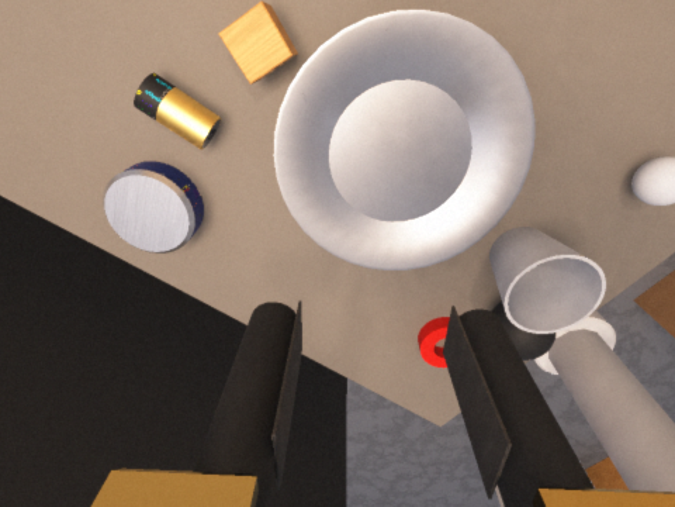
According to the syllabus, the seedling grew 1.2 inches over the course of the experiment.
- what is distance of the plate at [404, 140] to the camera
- About 13.4 inches
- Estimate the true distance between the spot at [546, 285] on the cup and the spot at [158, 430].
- About 21.6 inches
